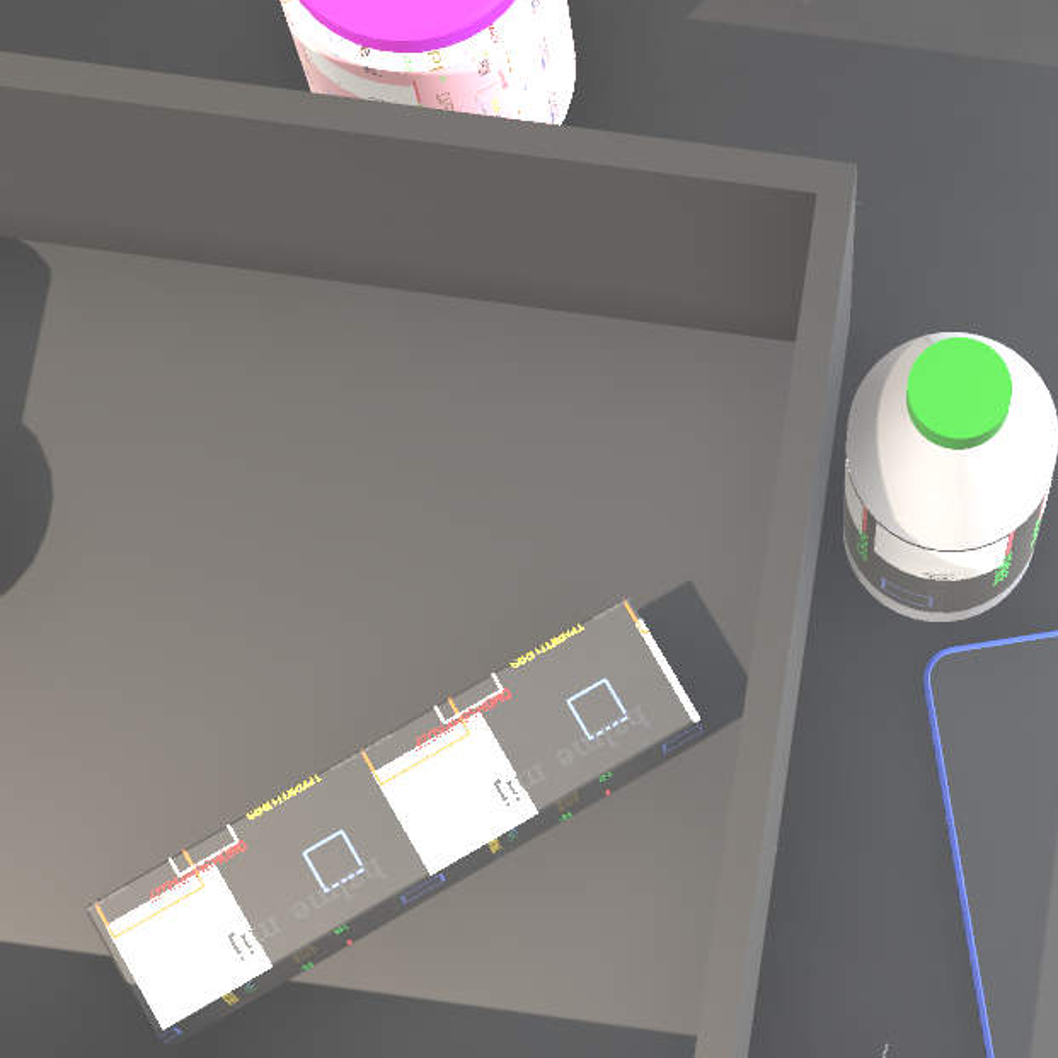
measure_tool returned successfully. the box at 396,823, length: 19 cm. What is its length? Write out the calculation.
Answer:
True size = 19.0 cm, as given
No estimate is needed, so the answer is 19.0 cm.
